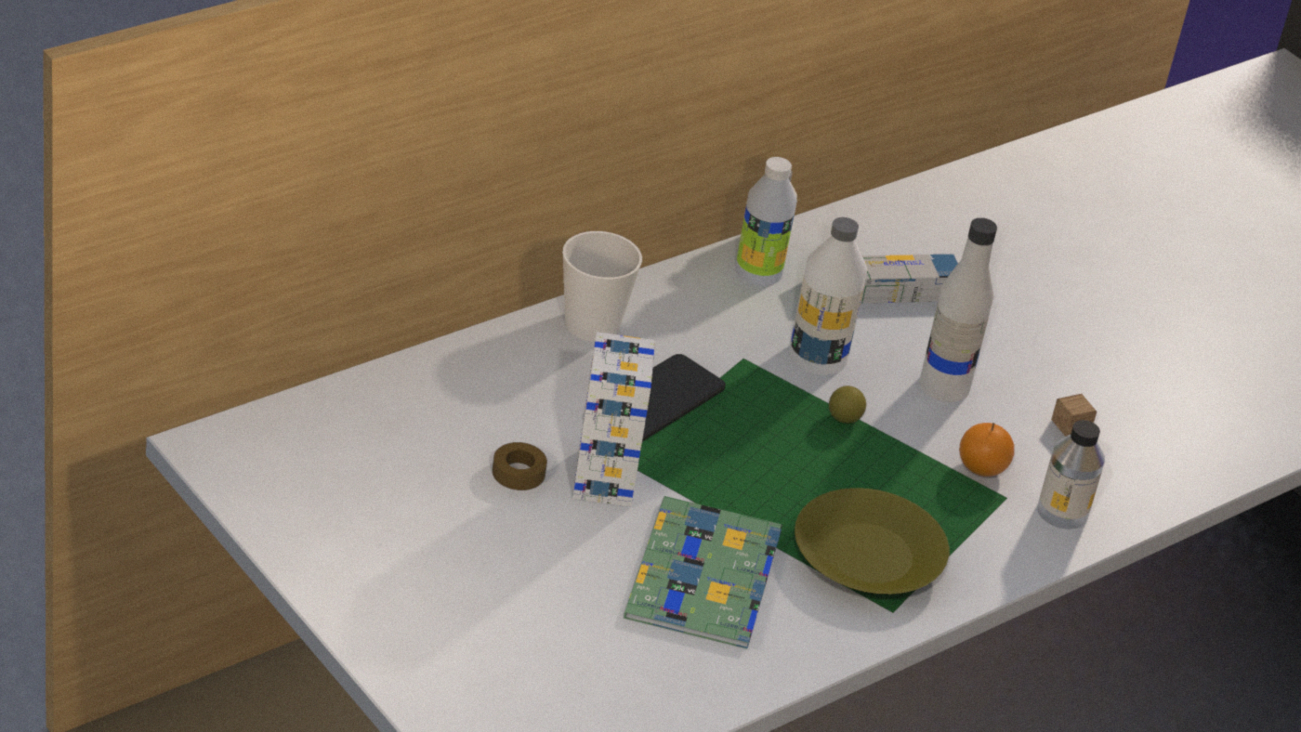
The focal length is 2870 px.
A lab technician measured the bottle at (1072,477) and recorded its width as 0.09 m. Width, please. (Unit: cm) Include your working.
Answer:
Actual size ≈ 9.0 cm (as stated)
Answer: 9.0 cm
